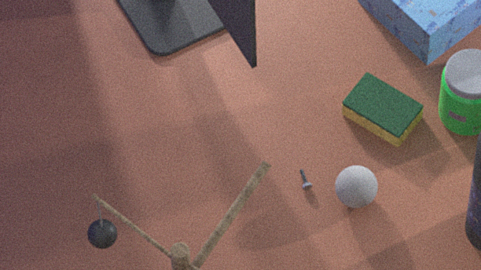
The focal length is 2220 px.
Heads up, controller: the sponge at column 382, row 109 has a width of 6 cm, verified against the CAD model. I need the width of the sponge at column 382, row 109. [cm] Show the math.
True size = 6.0 cm (from the question)
Answer: 6.0 cm
